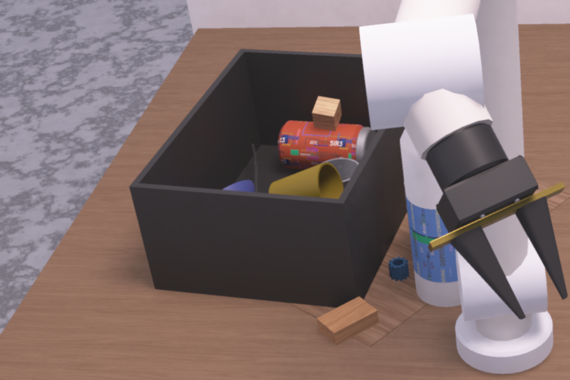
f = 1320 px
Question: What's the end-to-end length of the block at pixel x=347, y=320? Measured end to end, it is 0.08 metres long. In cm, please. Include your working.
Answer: Actual size = 8.0 cm (as stated)
So the length is 8.0 cm.
